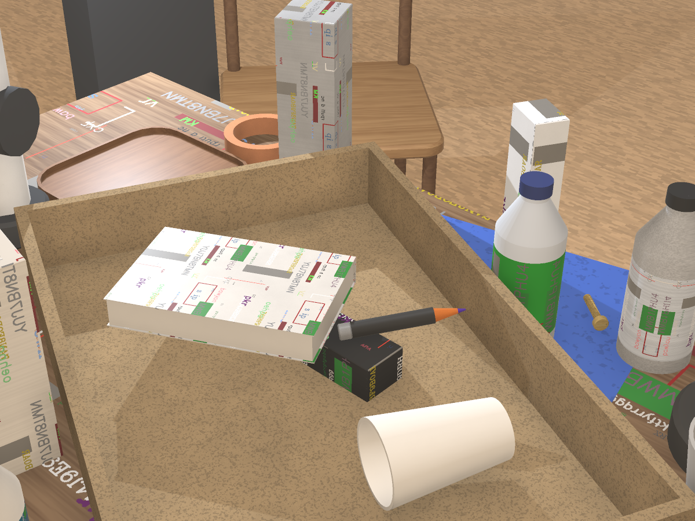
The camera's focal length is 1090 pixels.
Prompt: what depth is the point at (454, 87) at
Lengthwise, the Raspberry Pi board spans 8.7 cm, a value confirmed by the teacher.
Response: 343.6 cm

